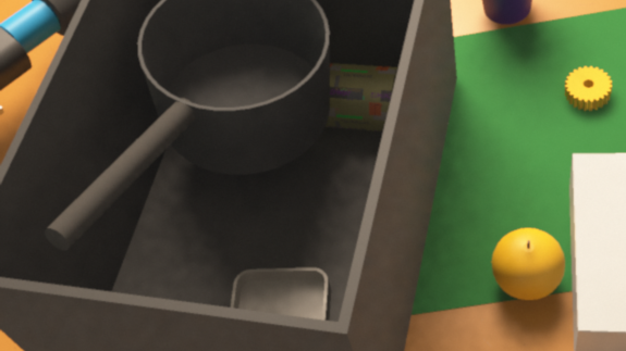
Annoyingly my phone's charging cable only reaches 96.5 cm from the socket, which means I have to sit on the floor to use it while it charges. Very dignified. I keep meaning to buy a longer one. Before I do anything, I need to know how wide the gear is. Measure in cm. About 4.5 cm.
